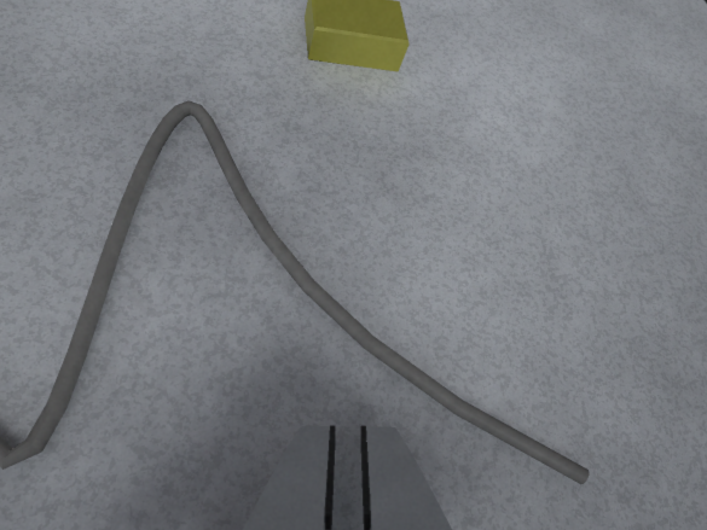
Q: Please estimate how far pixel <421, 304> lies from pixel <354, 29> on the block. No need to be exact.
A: About 0.11 m
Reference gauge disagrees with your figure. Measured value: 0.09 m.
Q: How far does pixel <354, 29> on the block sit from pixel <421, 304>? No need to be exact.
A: 0.09 m
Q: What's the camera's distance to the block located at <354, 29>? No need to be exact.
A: About 0.17 m
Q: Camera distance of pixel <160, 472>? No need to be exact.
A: About 0.1 m
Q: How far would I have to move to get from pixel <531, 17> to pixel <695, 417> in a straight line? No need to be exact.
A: About 0.16 m
